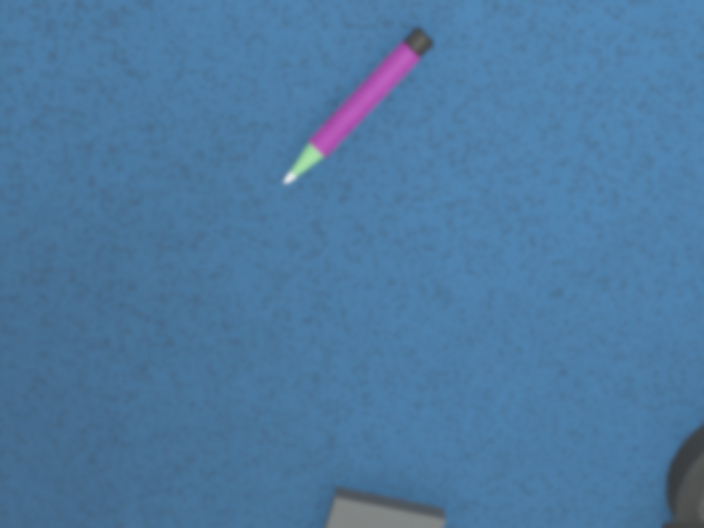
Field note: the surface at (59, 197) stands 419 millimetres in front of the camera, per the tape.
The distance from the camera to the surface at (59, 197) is 419 millimetres.
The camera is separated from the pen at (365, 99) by 384 millimetres.
